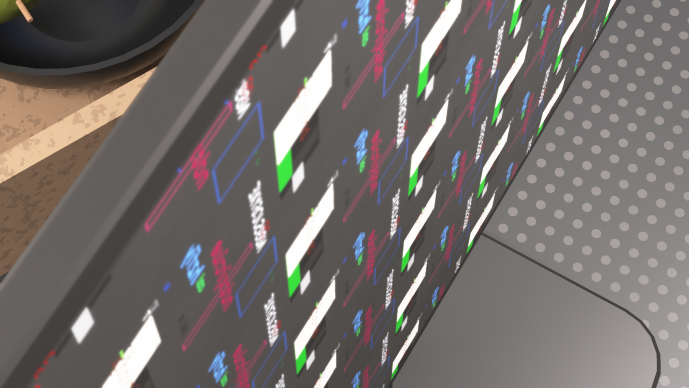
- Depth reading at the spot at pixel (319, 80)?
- approx. 25.2 cm
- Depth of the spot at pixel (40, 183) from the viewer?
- approx. 61.1 cm
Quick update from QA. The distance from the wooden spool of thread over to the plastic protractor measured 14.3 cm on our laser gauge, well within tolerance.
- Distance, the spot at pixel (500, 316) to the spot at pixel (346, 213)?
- approx. 32.6 cm
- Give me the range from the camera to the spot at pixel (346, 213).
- approx. 32.3 cm
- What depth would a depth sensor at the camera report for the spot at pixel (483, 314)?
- approx. 63.9 cm
